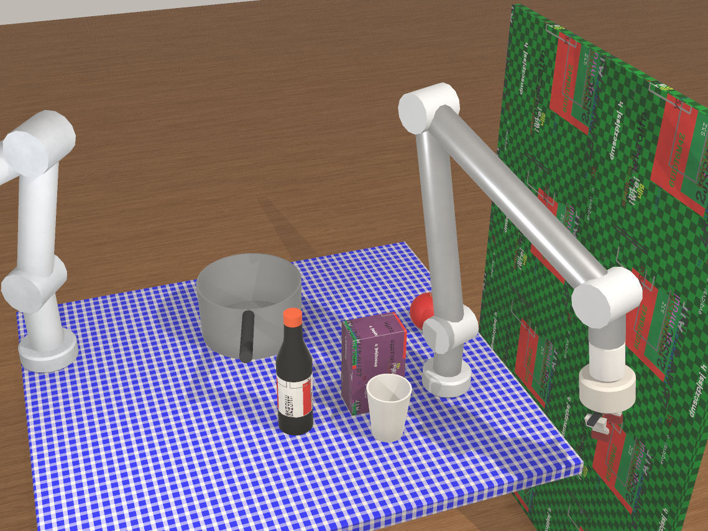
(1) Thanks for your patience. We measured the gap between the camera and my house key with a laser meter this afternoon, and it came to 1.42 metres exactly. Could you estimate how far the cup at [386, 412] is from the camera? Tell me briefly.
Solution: Maybe 1.5 metres.
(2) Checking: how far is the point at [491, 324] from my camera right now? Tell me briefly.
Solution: About 2.27 metres from the camera.
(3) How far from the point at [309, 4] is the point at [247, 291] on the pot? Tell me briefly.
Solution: Around 4.4 metres, point to point.
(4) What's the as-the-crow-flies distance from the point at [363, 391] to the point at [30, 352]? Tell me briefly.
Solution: They're about 0.62 metres apart.
